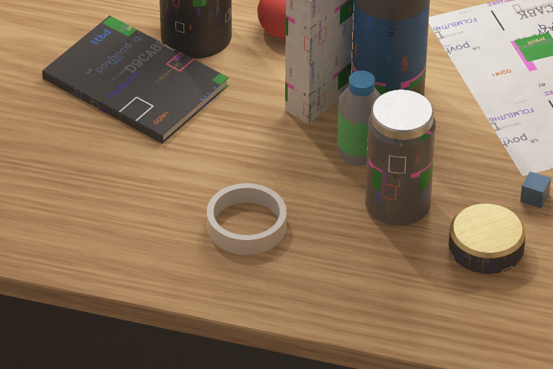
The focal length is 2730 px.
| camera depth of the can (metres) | 3.05 |
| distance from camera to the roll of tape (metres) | 3.15 |
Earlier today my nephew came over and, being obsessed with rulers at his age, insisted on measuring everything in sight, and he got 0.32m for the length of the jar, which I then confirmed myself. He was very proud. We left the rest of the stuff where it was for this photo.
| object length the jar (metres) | 0.32 |
